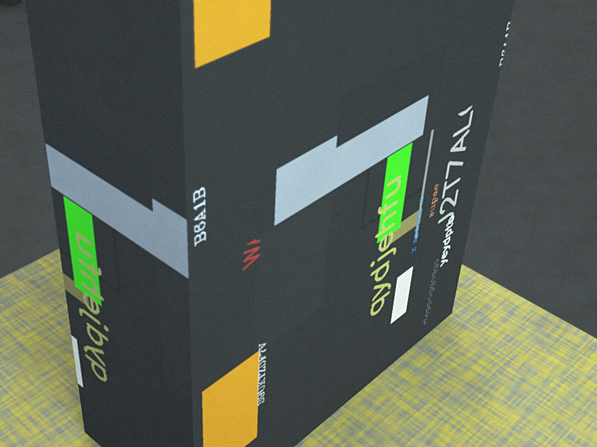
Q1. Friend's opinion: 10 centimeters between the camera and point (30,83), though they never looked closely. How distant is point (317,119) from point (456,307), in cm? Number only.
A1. 17.4

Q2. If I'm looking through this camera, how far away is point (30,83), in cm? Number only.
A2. 227.5

